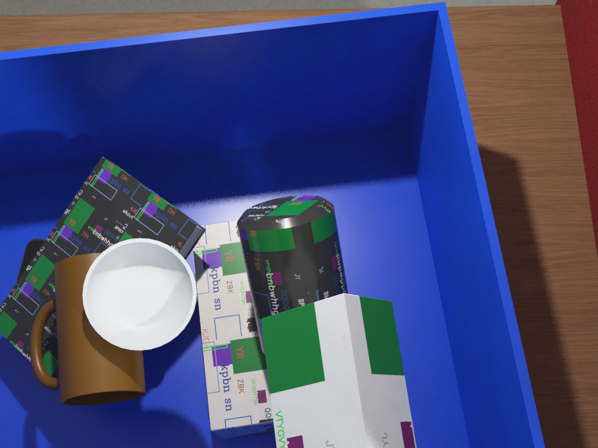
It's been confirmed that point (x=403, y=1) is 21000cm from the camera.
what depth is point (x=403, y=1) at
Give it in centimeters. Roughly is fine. About 202cm, going by the photo. Is 21000cm a typo?
